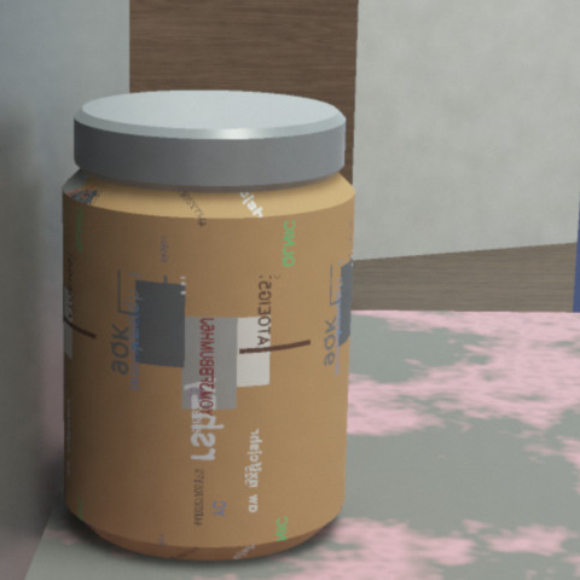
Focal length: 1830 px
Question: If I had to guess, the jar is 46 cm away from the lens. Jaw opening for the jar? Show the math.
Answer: Distance from the camera ≈ 45.3 cm
Edge pixels: (63, 325), (349, 325)
Size in the image = 349 - 63 = 286 px
Actual size = distance from the camera * size in the image / focal length = 45.3 * 286 / 1830 = 7.1 cm
